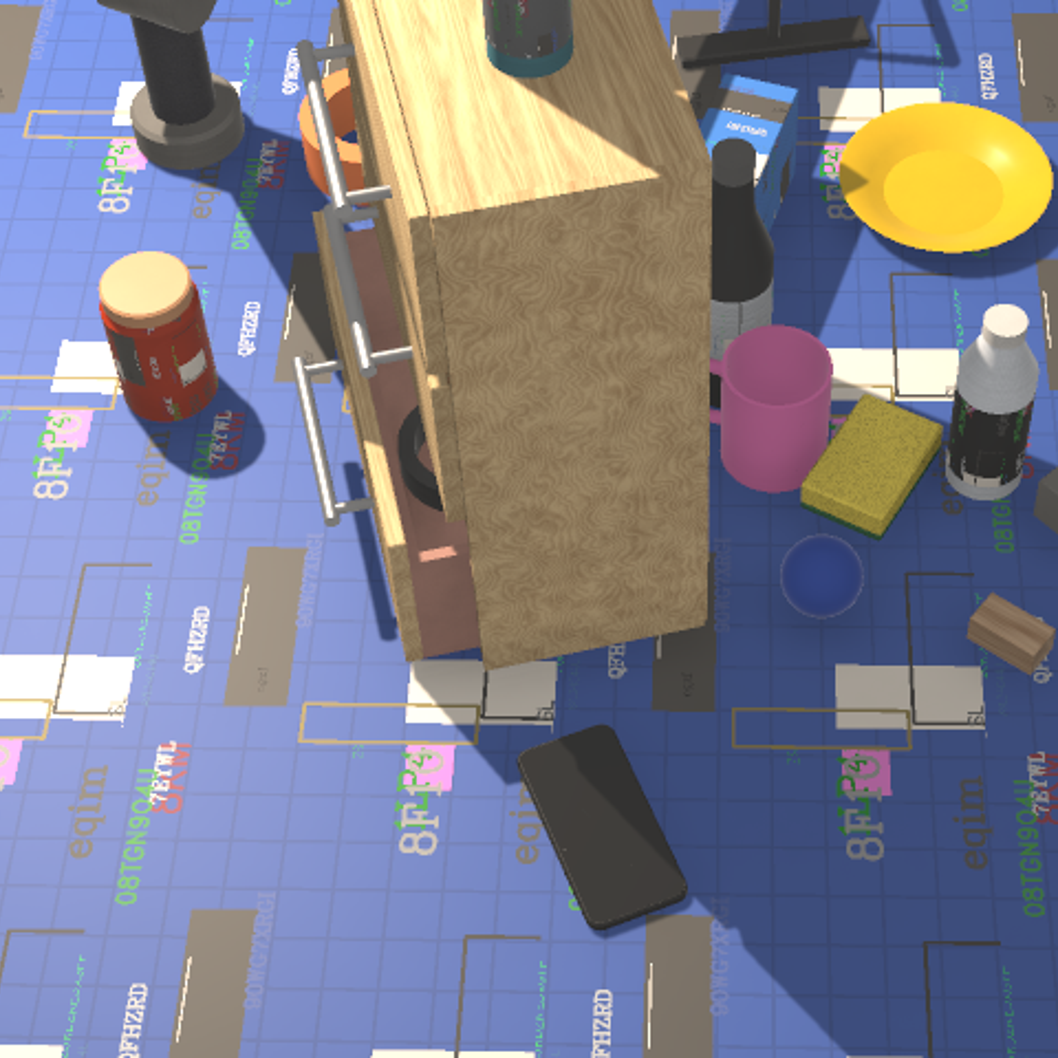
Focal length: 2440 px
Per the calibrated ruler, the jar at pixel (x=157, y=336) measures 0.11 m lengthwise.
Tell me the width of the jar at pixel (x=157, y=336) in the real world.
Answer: 0.06 m.
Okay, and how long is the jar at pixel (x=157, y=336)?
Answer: 0.11 m.
